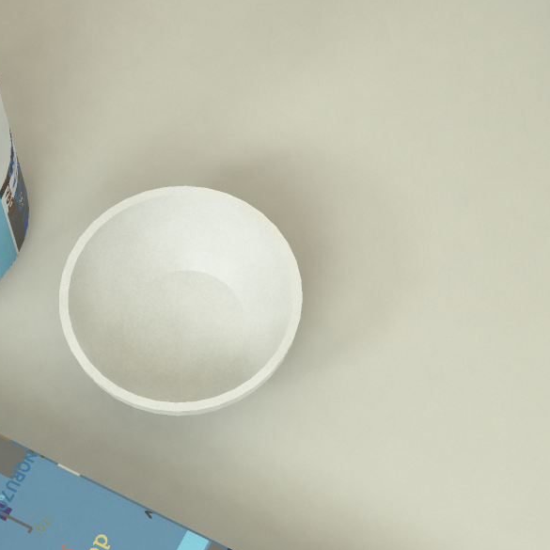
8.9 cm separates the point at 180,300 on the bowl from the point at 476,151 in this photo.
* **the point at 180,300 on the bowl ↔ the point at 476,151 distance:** 8.9 cm
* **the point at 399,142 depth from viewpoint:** 61 cm
